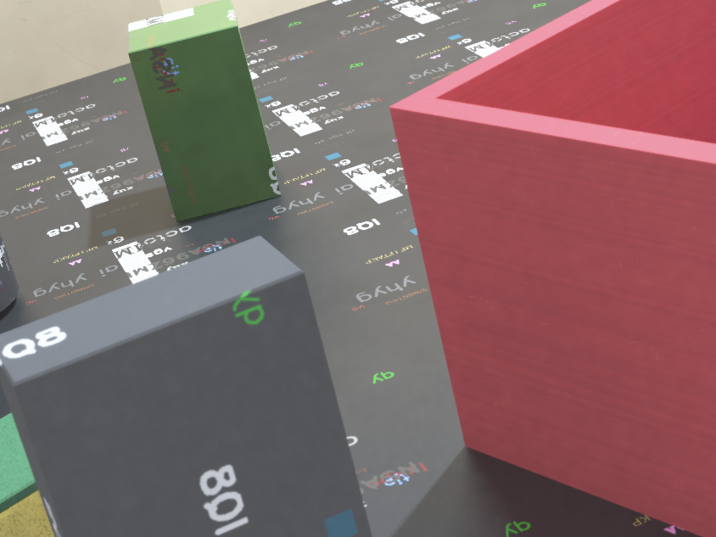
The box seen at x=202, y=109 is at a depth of 106.8 cm.
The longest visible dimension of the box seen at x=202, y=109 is 13.6 cm.
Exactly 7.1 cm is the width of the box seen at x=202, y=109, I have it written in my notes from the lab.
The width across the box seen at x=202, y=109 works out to 7.1 cm.
